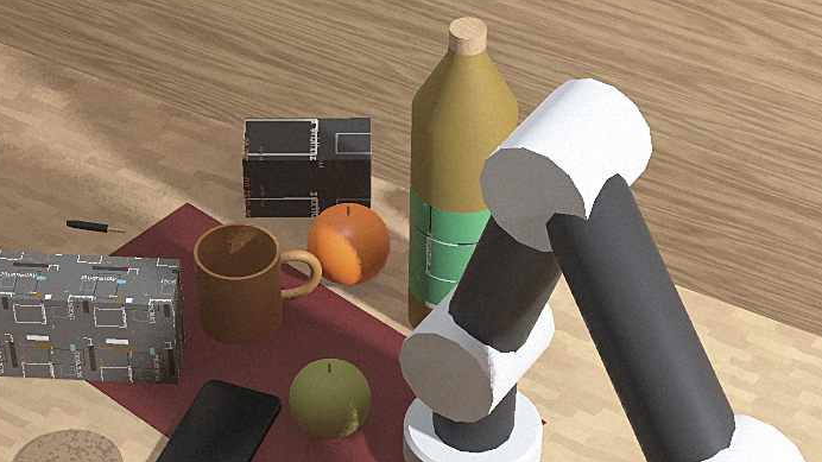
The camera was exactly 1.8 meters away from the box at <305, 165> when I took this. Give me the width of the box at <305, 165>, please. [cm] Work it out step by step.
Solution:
Depth = 180.0 cm (given)
Opposite edges: (242, 167), (370, 167)
Span in pixels = 370 − 242 = 128 px
Focal length ≈ 2180 px
True span = depth × span in pixels / focal length = 180.0 × 128 / 2180 = 10.6 cm
